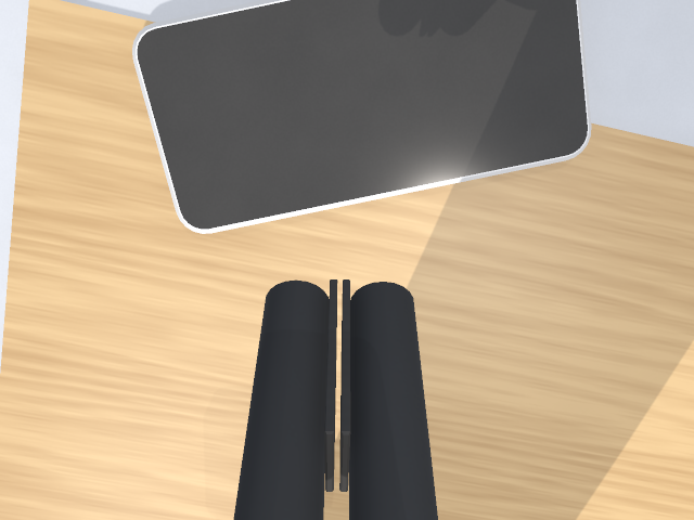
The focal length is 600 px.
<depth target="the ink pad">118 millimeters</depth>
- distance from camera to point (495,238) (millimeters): 218
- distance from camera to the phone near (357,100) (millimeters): 195
